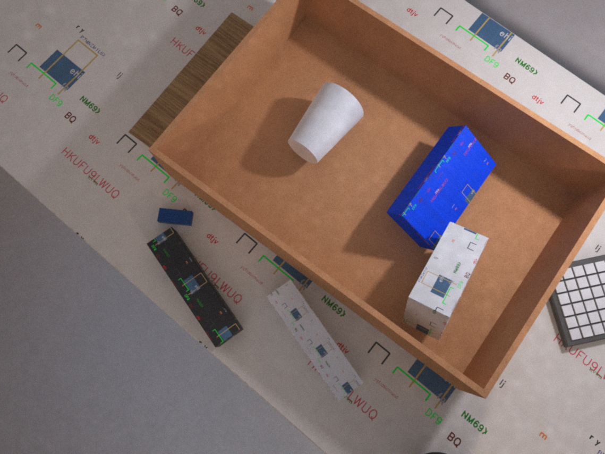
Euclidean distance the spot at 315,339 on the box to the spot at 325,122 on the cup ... 0.345 m.
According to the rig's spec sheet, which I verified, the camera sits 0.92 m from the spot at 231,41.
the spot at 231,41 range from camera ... 0.92 m.
